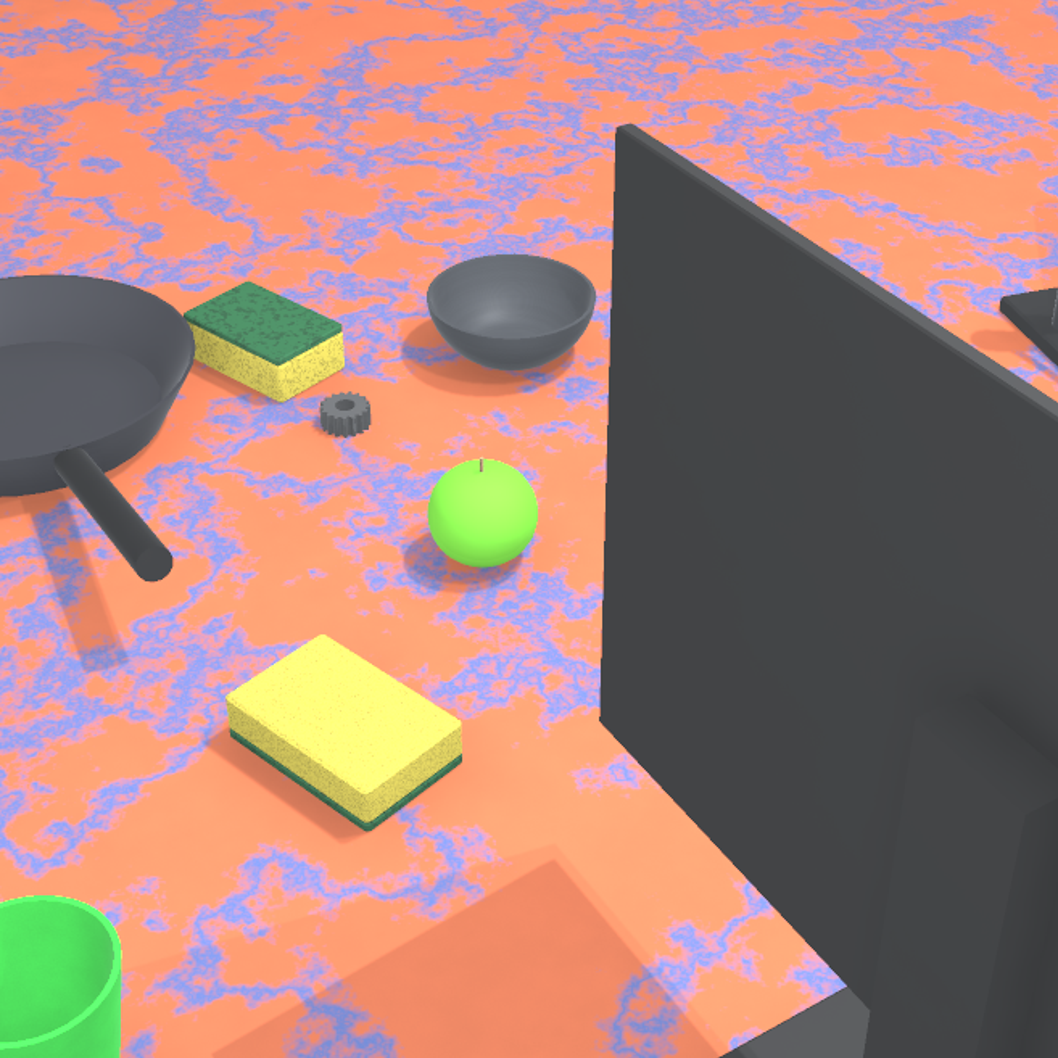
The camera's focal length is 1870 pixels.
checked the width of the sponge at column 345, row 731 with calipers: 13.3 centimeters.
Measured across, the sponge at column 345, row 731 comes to 13.3 centimeters.
